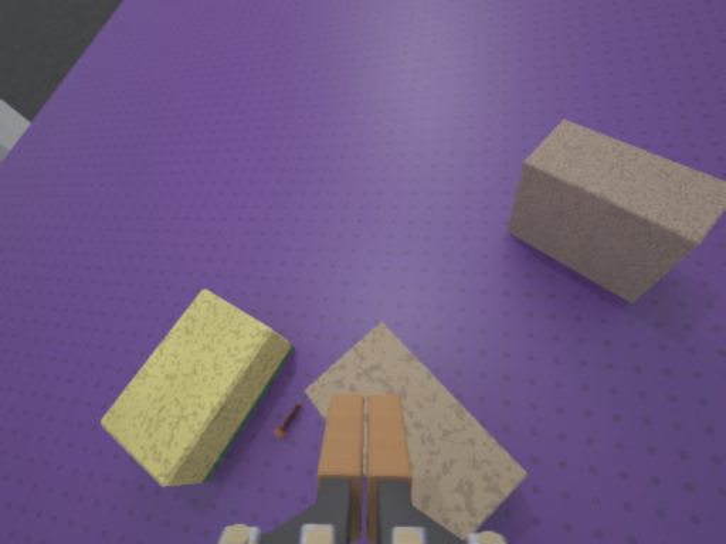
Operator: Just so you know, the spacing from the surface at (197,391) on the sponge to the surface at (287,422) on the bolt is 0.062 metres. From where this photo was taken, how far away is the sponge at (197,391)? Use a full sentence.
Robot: The z-distance from the camera to the sponge at (197,391) is 0.23 metres.
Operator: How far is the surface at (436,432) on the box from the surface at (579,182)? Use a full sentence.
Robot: The straight-line distance between the surface at (436,432) on the box and the surface at (579,182) is 0.157 metres.
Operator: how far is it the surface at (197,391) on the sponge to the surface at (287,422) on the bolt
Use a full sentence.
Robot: As the crow flies, the surface at (197,391) on the sponge to the surface at (287,422) on the bolt is 0.062 metres.
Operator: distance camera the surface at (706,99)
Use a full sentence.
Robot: The distance between the lens and the surface at (706,99) is 0.299 metres.
